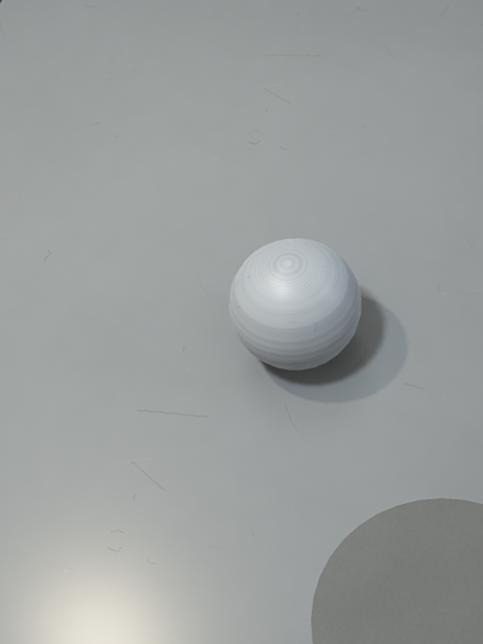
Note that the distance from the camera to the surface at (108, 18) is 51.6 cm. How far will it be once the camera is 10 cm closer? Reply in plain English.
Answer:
That would be 41.6 cm.
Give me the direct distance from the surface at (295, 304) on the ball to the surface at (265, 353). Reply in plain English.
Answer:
Taking depth into account, the surface at (295, 304) on the ball and the surface at (265, 353) are 2.1 cm apart.
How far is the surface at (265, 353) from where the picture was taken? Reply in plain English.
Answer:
The surface at (265, 353) is at a depth of 37.2 cm.
